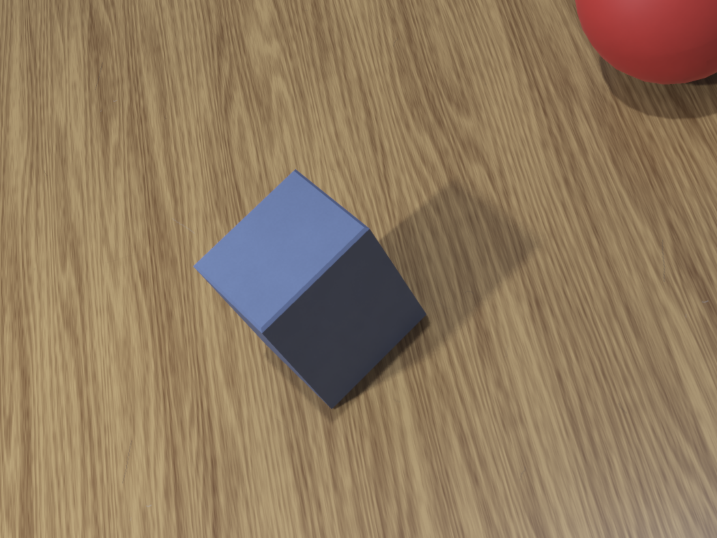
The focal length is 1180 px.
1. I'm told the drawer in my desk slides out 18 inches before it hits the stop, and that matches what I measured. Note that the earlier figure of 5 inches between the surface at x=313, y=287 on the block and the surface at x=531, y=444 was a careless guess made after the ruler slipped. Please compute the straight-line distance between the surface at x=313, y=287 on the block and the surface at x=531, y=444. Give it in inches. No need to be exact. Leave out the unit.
4
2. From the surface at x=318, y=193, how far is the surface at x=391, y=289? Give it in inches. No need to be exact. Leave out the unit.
2
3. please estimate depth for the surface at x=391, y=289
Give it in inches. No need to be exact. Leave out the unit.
19
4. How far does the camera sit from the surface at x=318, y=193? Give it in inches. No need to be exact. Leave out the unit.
19
